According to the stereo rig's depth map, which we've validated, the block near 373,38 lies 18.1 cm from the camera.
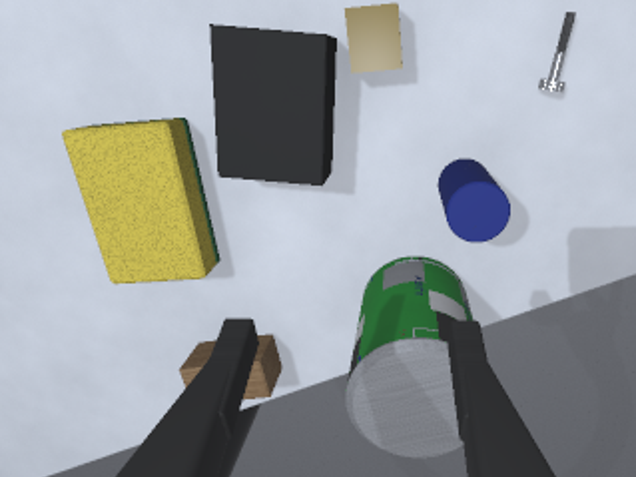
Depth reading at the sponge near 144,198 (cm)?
22 cm.
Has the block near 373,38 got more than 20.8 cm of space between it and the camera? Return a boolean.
false
